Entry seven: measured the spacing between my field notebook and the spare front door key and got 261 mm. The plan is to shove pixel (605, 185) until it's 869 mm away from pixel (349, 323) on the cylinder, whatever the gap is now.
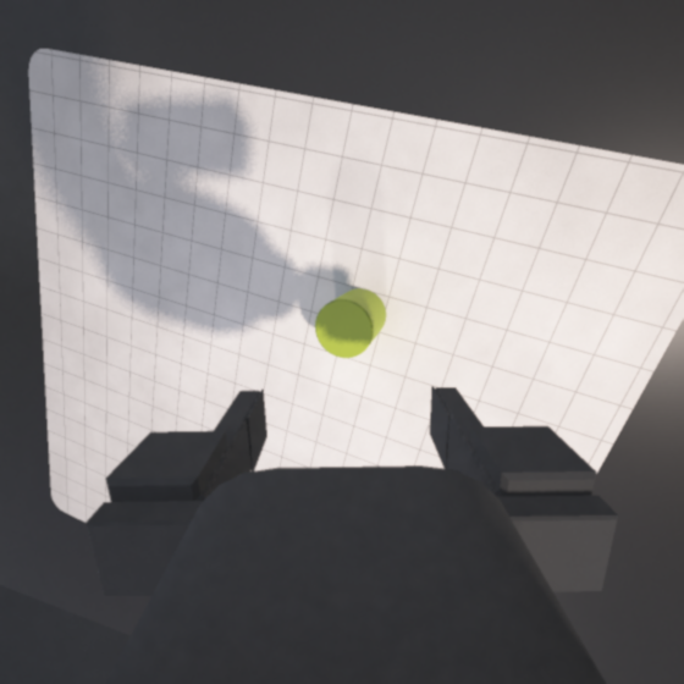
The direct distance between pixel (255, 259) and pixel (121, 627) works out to 440 mm.
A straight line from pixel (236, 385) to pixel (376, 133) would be 189 mm long.
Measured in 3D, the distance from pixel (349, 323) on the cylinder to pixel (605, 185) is 141 mm.
